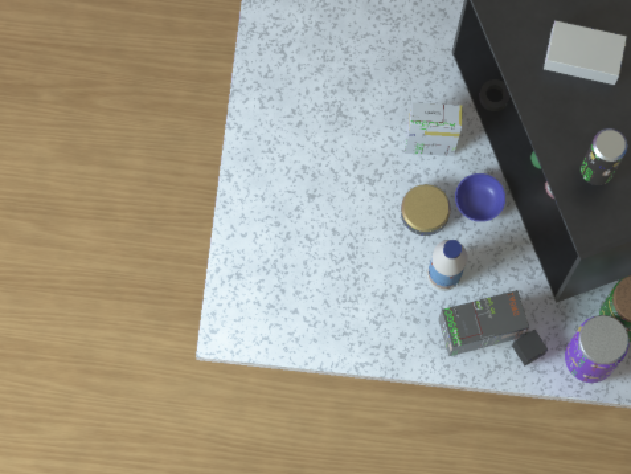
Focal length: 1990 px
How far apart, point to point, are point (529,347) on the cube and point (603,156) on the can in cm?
44 centimeters
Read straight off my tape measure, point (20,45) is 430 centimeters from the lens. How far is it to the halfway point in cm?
215 centimeters
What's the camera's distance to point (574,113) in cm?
319 centimeters
